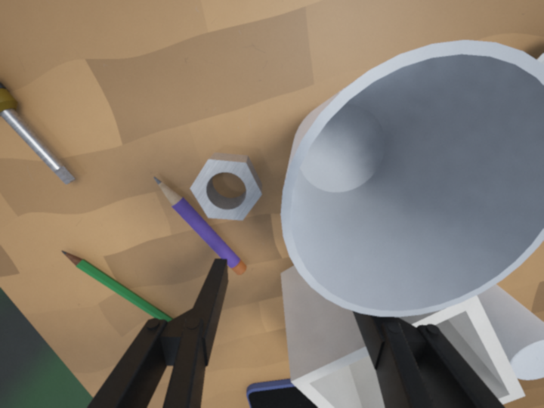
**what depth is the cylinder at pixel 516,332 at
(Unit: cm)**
15.4 cm

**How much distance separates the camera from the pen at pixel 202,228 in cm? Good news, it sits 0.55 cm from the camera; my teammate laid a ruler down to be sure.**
0.55 cm can't be right. It looks like about 17.7 cm.

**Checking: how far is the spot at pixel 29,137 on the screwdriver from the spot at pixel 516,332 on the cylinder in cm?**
31.6 cm

